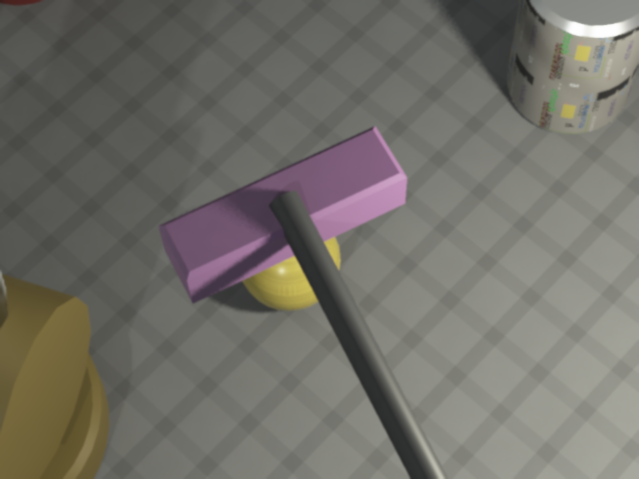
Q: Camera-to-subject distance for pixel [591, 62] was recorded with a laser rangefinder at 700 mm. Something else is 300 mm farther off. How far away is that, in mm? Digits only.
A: 1000
